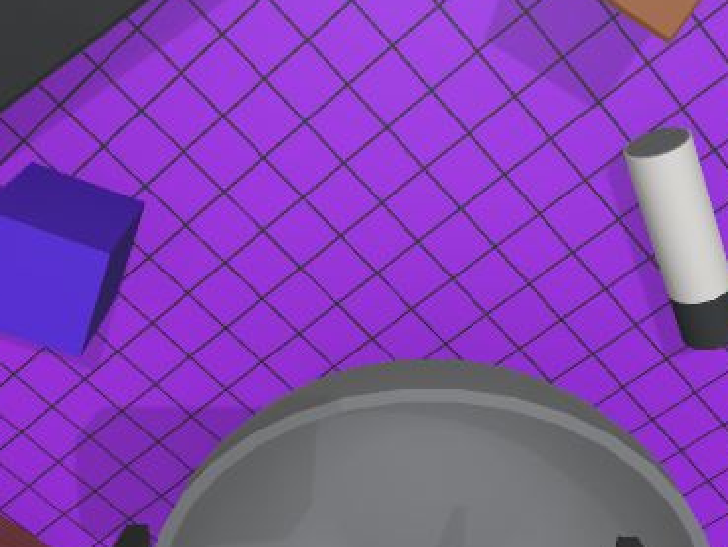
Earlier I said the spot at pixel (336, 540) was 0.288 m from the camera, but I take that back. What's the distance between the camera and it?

0.245 m

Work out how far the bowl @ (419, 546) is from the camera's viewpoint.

0.245 m

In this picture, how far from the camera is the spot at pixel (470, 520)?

0.24 m

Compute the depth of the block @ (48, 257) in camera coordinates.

0.183 m

